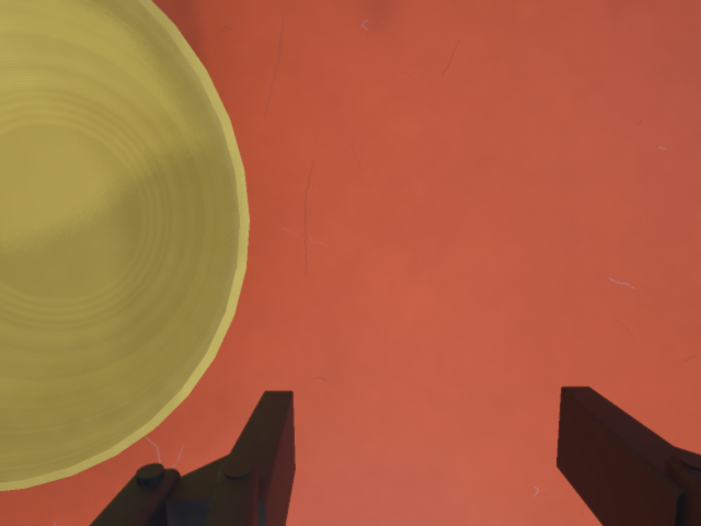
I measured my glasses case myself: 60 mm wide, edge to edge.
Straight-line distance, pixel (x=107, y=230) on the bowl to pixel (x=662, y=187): 254 mm.
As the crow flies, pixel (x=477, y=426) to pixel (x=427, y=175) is 124 mm.
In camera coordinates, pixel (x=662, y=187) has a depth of 221 mm.
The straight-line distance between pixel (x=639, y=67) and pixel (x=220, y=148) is 190 mm.
